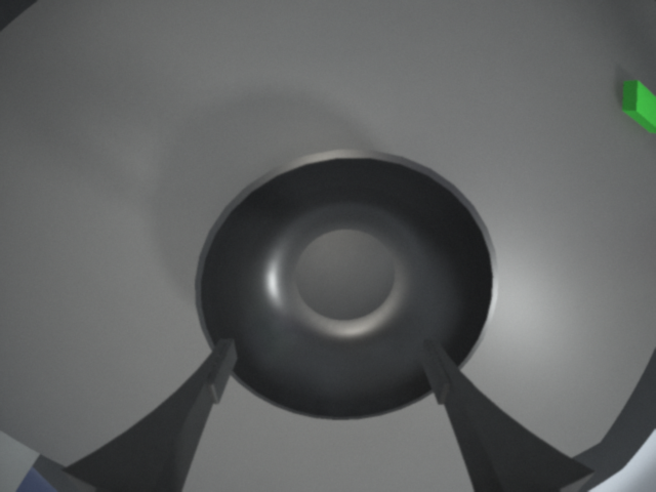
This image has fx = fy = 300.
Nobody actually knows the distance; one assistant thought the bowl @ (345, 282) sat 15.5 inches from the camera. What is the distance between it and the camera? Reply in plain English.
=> Close to 6.9 inches.
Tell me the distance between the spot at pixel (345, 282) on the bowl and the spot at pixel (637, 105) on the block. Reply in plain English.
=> Straight line: 10.1 inches.
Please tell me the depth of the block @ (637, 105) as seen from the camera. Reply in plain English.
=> It's about 4.8 inches away.
